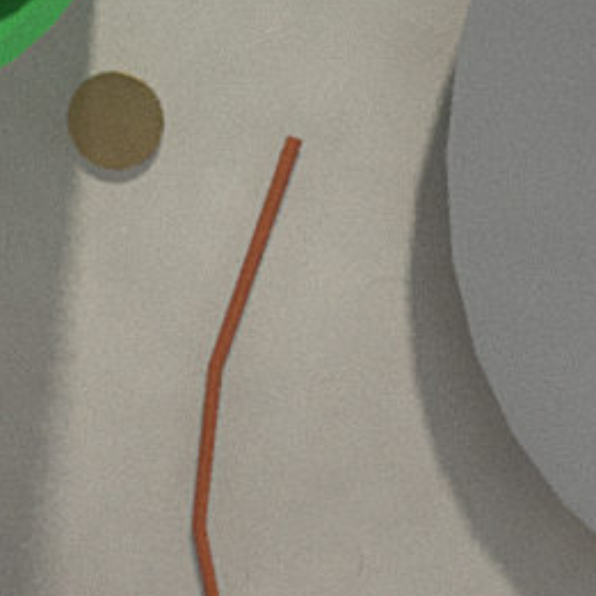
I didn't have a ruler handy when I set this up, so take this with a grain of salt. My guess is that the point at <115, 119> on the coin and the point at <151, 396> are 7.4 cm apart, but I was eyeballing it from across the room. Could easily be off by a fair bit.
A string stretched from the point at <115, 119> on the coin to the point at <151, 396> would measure 6.5 cm.
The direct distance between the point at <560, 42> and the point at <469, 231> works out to 4.2 cm.
